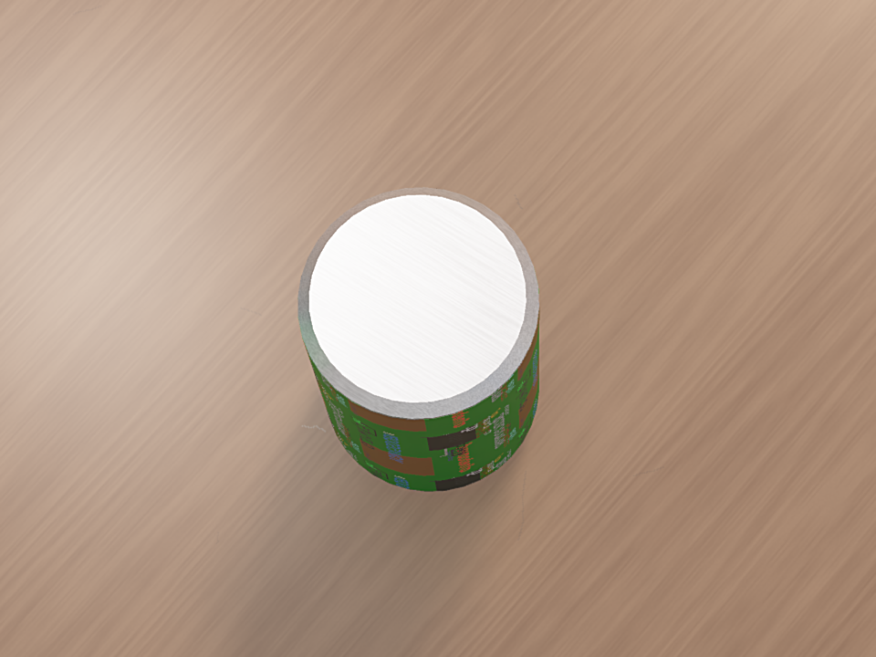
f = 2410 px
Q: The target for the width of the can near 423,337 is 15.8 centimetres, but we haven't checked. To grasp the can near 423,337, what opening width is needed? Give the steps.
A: Distance from the camera ≈ 73.3 cm
Opposite edges: (303, 339), (538, 339)
Apparent size = 538 − 303 = 235 px
True size = distance from the camera × apparent size ÷ focal length = 73.3 × 235 ÷ 2410 = 7.1 cm
